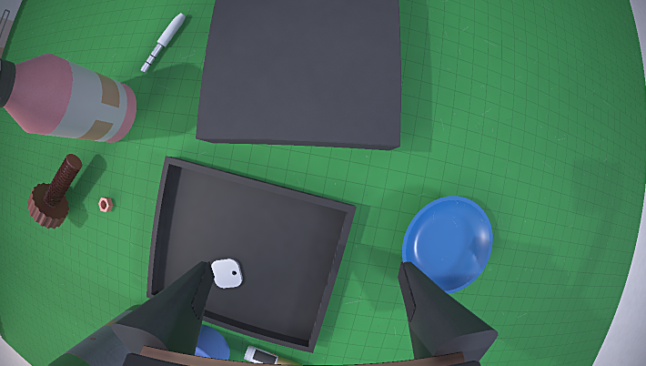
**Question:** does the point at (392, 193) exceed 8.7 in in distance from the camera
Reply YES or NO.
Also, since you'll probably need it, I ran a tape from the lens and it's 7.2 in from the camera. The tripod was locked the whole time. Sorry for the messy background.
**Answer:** NO

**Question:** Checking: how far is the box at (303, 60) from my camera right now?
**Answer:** 6 in

